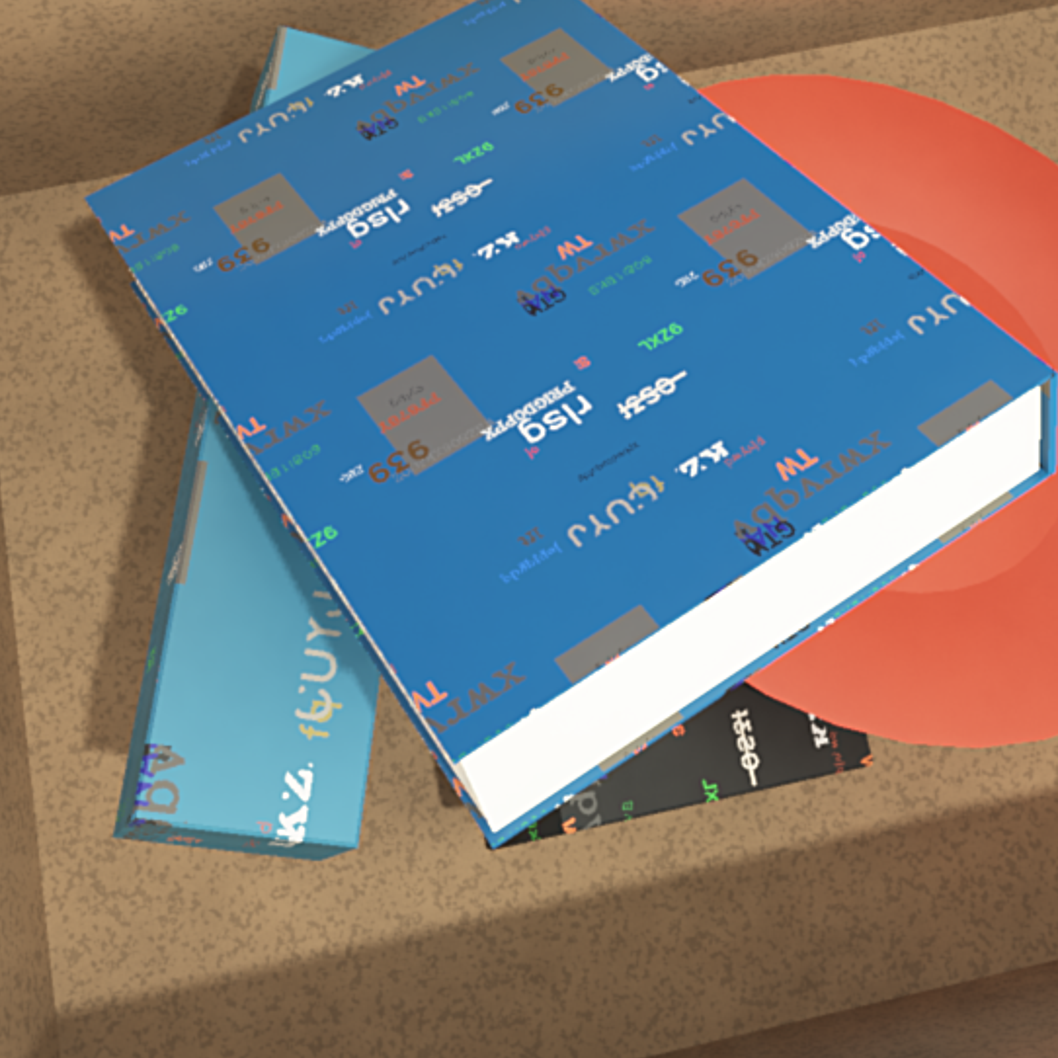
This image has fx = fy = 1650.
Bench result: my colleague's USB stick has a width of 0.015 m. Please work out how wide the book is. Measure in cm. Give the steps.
Depth: about 31.1 cm
Endpoints: (285, 526), (816, 183)
Size in pixels = sqrt((816 - 285)^2 + (526 - 183)^2) = 632 px
Actual size = depth * size in pixels / focal length = 31.1 * 632 / 1650 = 11.9 cm
